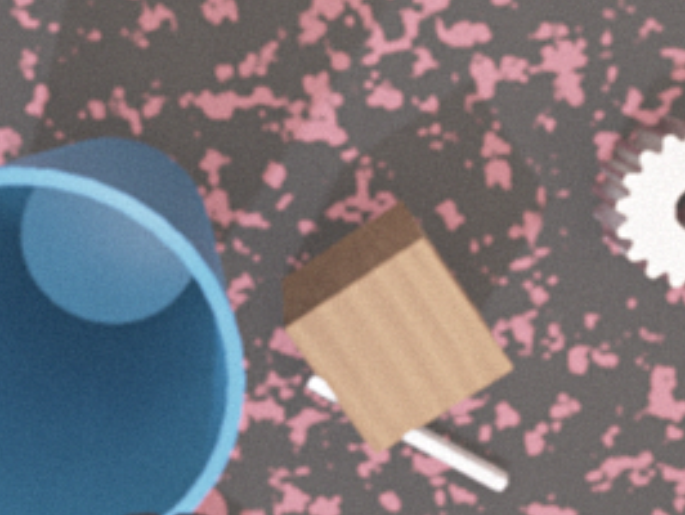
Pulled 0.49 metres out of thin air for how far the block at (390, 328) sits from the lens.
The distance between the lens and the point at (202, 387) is 0.23 metres.
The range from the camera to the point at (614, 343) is 0.32 metres.
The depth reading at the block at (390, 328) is 0.27 metres.
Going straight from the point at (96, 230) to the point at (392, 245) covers 0.09 metres.
